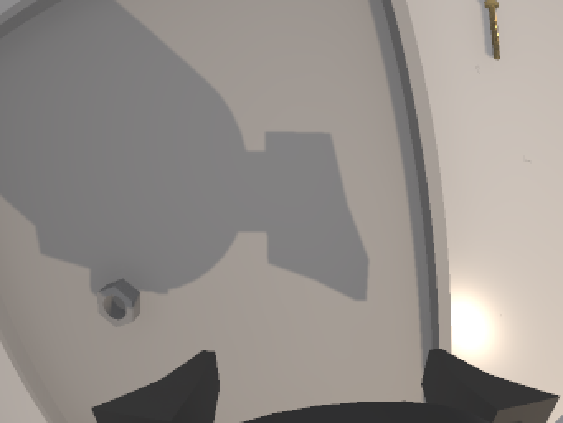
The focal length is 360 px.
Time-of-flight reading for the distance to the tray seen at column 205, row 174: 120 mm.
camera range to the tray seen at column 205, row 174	120 mm
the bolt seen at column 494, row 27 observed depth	102 mm
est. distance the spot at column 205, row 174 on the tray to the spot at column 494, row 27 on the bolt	118 mm
